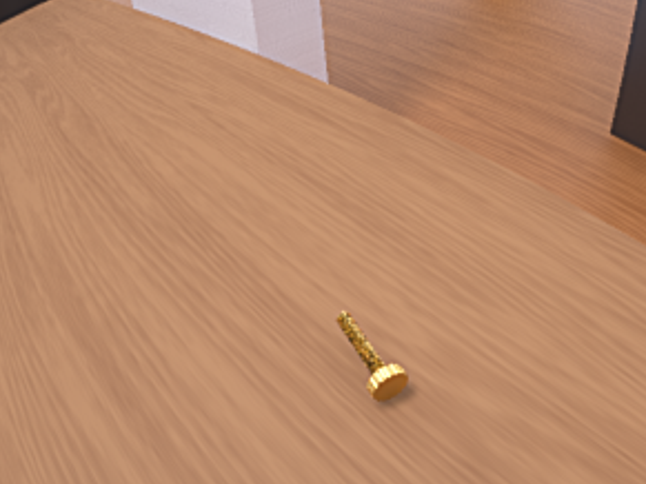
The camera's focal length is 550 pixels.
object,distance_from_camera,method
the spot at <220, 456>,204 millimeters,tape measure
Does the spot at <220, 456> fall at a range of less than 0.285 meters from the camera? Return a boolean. True
